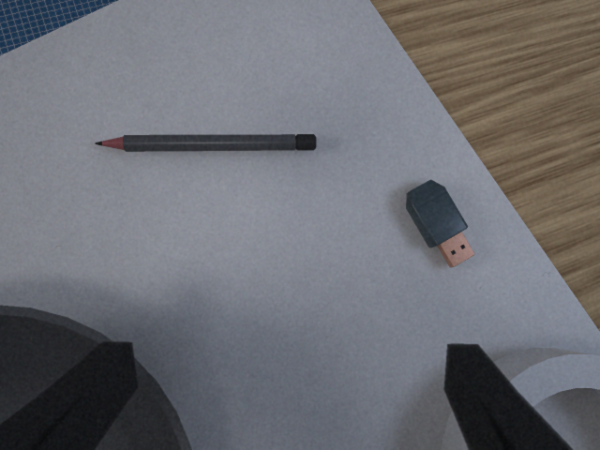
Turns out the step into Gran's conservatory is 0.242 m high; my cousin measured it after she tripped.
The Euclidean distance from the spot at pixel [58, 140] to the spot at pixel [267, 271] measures 0.107 m.
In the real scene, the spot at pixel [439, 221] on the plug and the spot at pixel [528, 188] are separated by 0.055 m, point to point.
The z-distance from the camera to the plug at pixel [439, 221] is 0.192 m.
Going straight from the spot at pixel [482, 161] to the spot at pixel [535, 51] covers 0.069 m.
